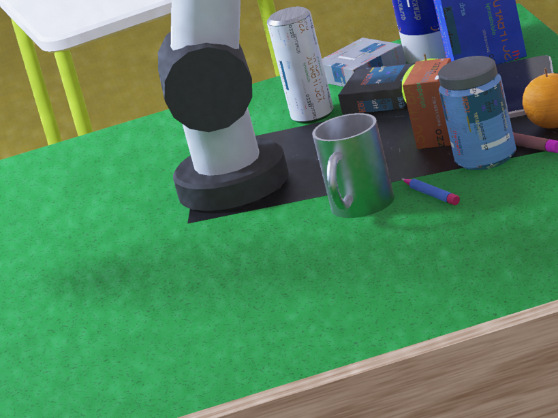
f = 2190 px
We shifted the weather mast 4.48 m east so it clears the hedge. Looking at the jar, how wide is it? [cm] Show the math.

Distance from the camera ~ 235.7 cm
Edge pixels: (445, 119), (507, 106)
Size in pixels = sqrt((507 - 445)**2 + (119 - 106)**2) = 63 px
Real size = distance from the camera * size in pixels / focal length = 235.7 * 63 / 2190 = 6.8 cm
